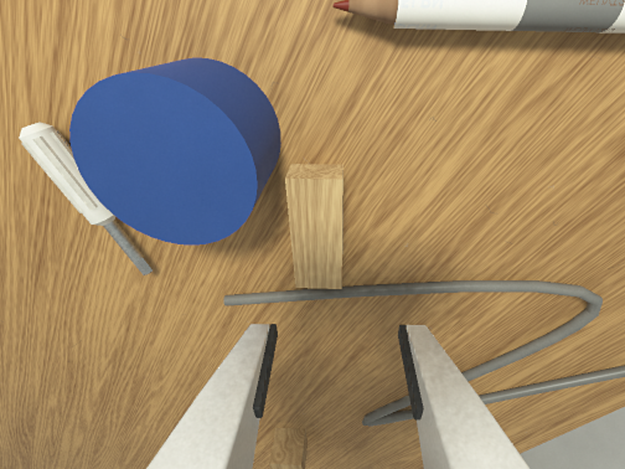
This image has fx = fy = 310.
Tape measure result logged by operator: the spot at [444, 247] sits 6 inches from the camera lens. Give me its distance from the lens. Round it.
6 inches
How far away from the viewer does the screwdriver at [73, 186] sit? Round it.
6 inches
